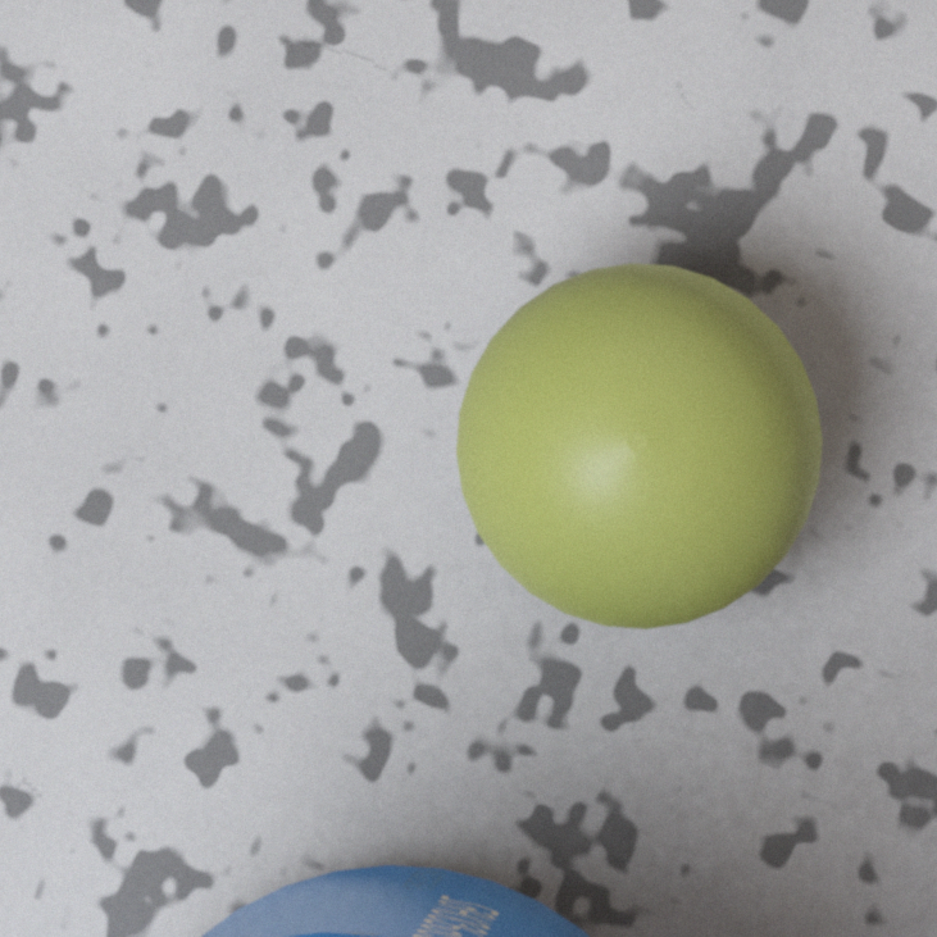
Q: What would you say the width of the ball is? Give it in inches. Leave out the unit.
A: 1.6
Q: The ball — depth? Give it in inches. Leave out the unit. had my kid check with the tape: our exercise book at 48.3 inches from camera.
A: 18.5
